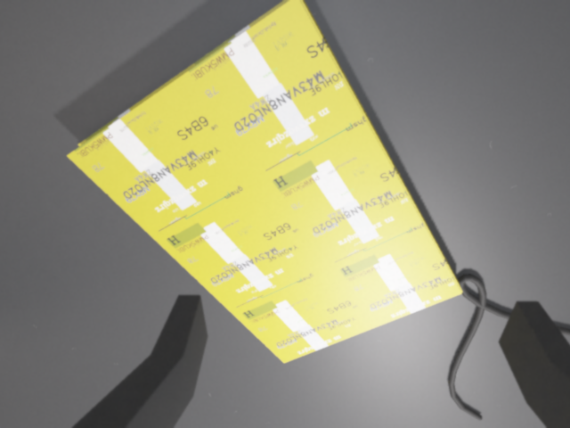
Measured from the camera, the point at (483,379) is 38.2 cm away.
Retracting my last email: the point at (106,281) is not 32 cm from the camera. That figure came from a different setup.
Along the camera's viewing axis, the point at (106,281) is 31.8 cm out.
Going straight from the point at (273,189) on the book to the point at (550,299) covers 24.3 cm.
